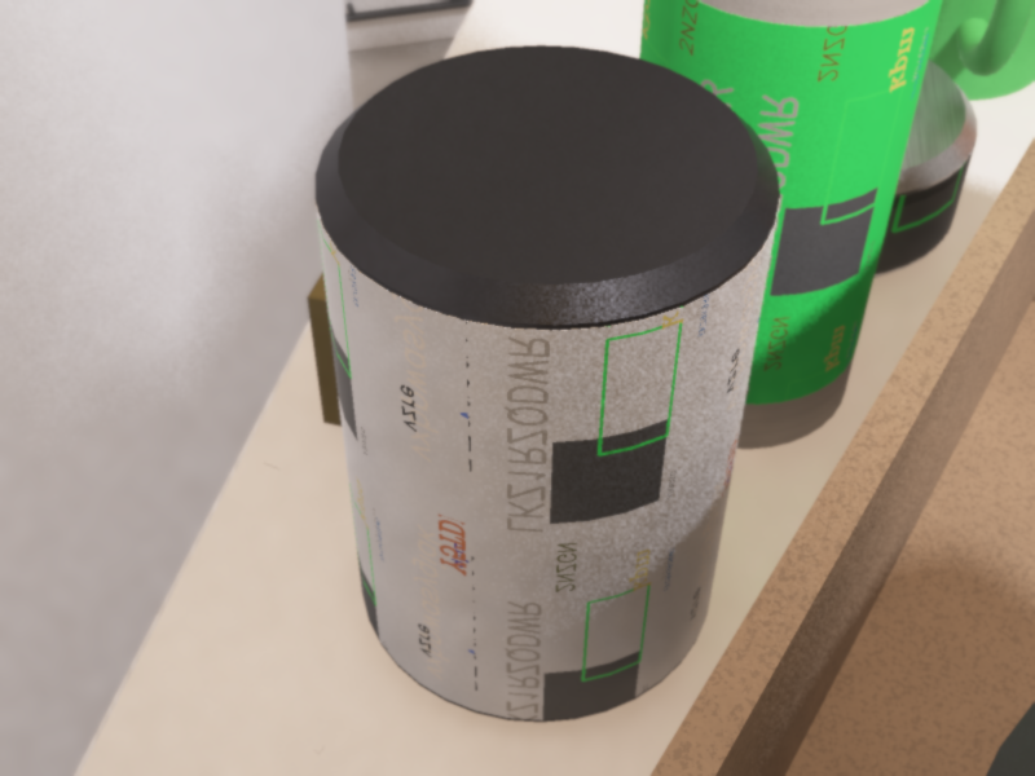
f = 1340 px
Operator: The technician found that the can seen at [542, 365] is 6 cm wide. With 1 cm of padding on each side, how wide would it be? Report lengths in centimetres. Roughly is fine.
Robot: 8 cm
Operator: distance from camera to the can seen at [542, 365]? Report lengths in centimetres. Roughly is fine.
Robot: Around 17 cm
